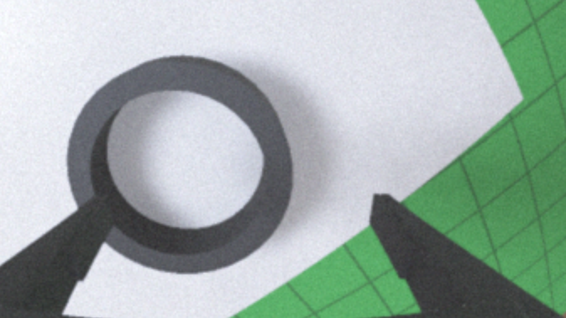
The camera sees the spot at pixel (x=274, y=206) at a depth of 16.3 cm.
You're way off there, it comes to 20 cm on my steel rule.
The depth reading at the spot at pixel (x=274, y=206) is 20 cm.
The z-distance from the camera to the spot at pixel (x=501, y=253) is 27.3 cm.
